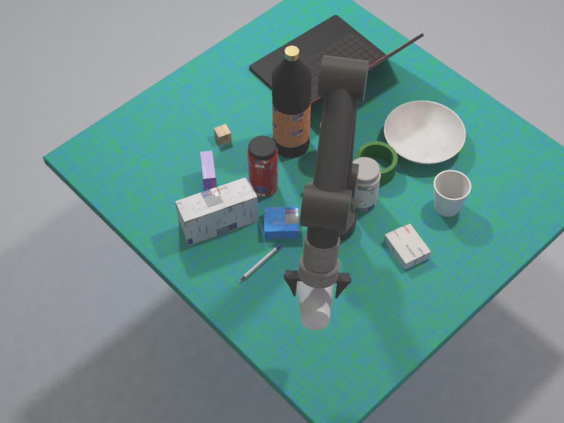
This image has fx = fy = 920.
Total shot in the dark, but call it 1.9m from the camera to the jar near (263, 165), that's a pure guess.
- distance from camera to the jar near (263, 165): 2m
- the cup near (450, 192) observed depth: 2.1m
